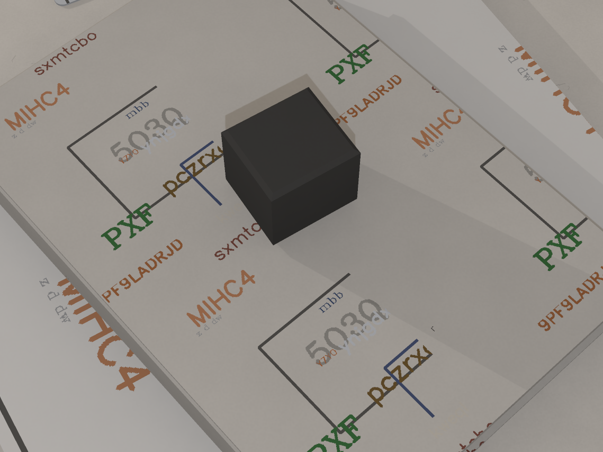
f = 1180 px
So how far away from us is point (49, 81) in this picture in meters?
0.388
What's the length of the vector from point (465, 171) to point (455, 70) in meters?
0.054
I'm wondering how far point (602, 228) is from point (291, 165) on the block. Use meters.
0.109
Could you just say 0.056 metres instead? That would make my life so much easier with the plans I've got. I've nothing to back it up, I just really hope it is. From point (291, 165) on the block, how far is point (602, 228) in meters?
0.109
